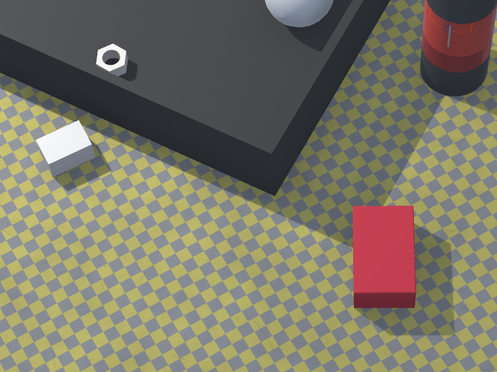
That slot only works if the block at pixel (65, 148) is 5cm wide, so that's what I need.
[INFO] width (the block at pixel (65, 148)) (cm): 4
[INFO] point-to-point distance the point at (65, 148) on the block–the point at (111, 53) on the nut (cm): 11
